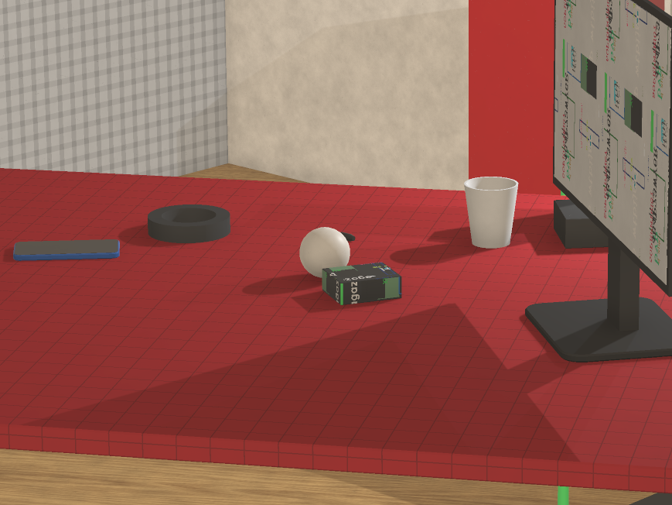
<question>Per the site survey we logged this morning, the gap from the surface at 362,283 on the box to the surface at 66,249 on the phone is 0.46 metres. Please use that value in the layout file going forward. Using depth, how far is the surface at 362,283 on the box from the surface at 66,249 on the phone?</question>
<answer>0.46 metres</answer>
